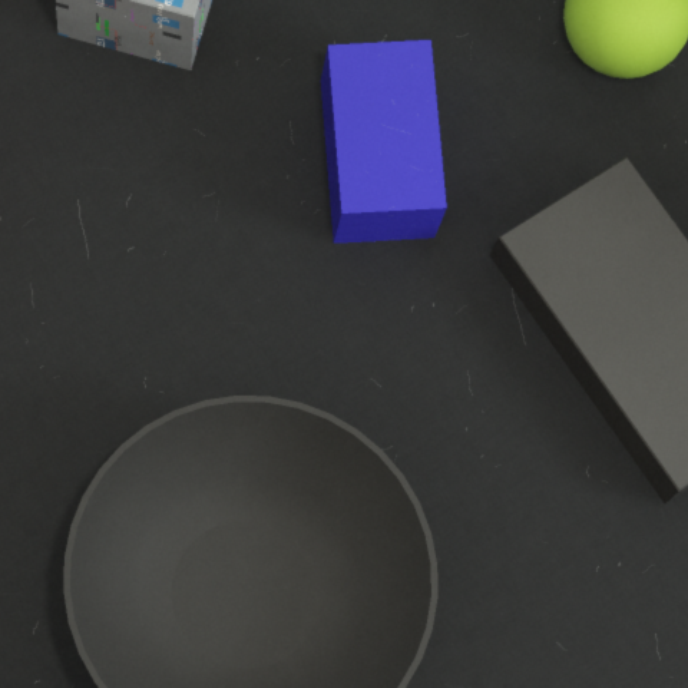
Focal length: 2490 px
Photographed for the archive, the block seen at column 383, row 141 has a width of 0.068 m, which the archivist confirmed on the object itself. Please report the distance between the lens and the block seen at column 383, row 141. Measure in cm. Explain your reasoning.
True span: about 6.8 cm (from the question)
Endpoints: (325, 145), (438, 136)
Span in pixels = sqrt((438 - 325)^2 + (145 - 136)^2) = 113 px
Depth = focal length * true span / span in pixels = 2490 * 6.8 / 113 = 149.8 cm
